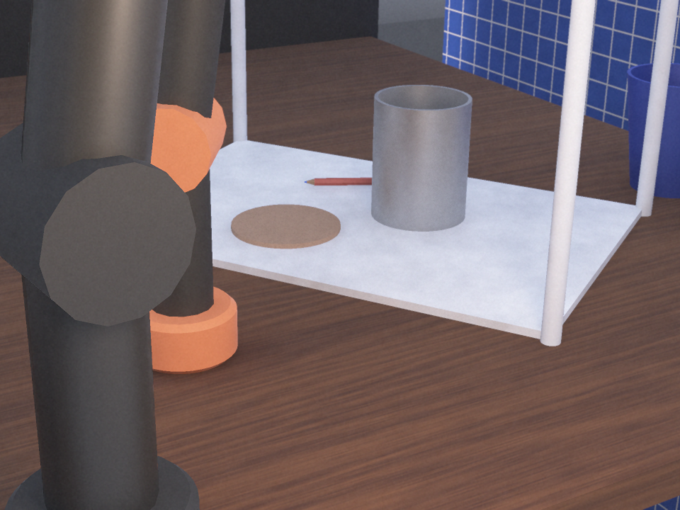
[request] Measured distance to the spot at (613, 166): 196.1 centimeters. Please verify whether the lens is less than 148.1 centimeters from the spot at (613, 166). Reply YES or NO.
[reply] NO
